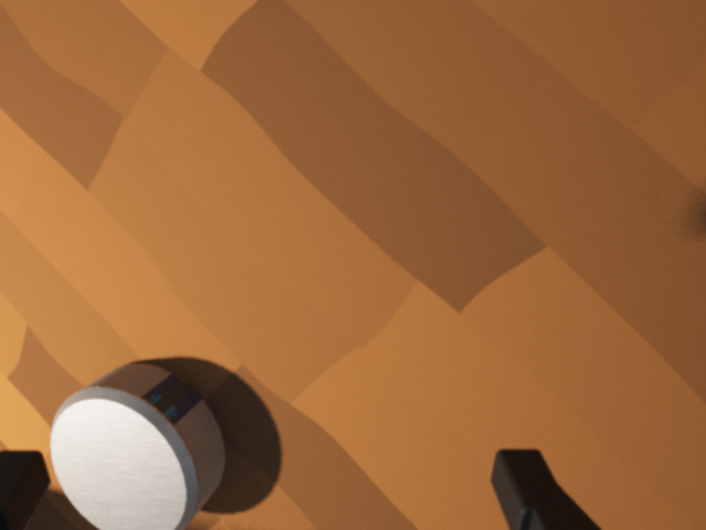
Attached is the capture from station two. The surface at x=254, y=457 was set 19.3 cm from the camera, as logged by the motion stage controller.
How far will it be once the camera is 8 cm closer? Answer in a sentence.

That would be 11.3 cm.

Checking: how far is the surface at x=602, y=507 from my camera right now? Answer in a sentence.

The depth of the surface at x=602, y=507 is 16.4 cm.

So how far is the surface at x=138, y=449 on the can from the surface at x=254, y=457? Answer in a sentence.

As the crow flies, the surface at x=138, y=449 on the can to the surface at x=254, y=457 is 4.3 cm.

